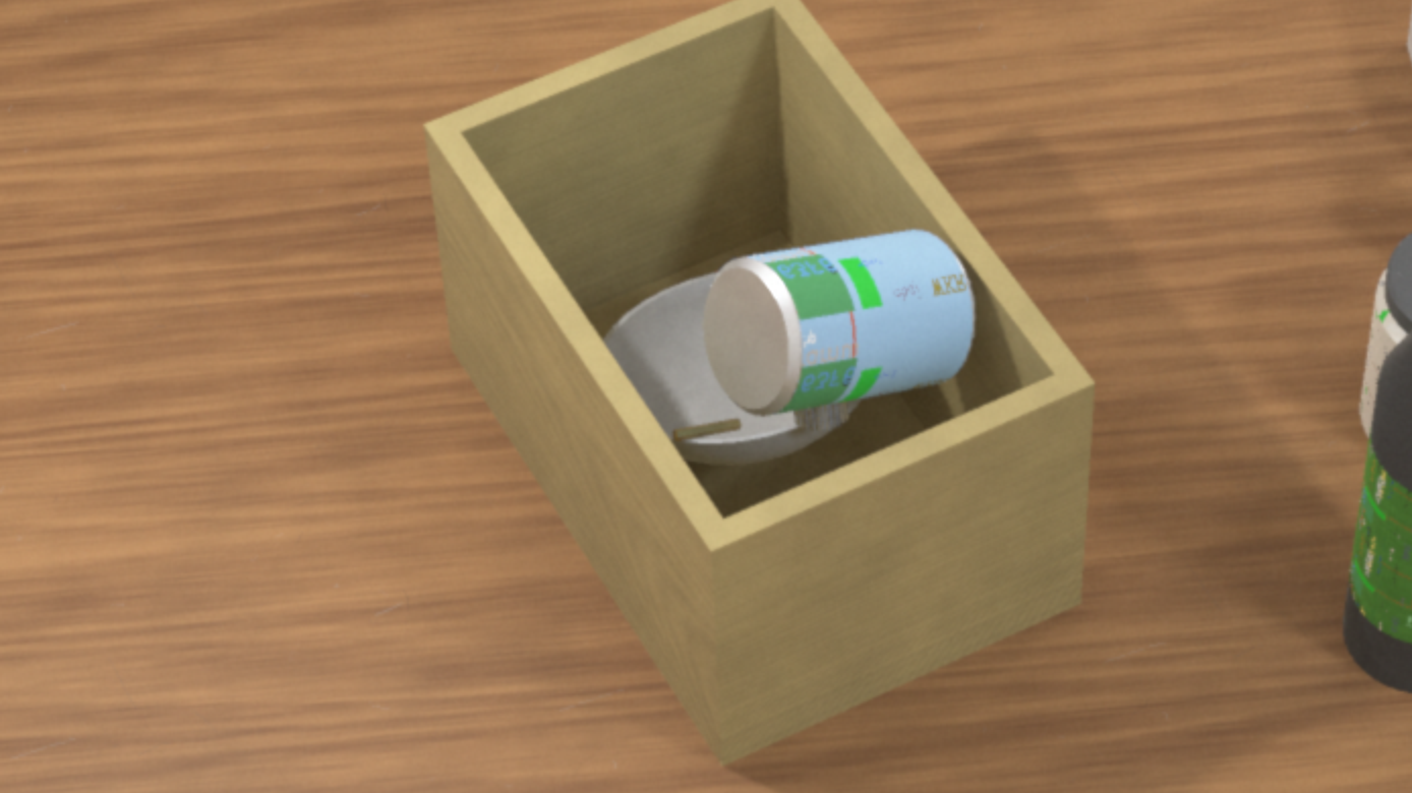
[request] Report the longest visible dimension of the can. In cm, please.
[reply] 13 centimeters
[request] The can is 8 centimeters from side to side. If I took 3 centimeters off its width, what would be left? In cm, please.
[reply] 5 centimeters
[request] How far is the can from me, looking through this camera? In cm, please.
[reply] 211 centimeters
